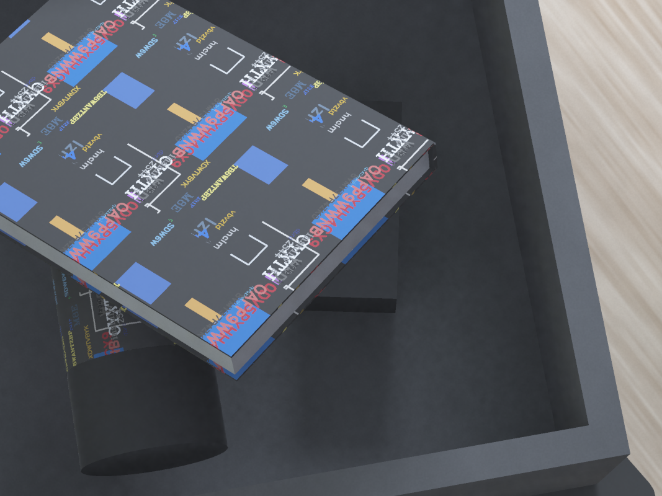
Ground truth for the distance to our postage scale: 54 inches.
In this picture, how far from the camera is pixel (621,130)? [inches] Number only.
39.4
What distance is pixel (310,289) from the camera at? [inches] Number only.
32.4
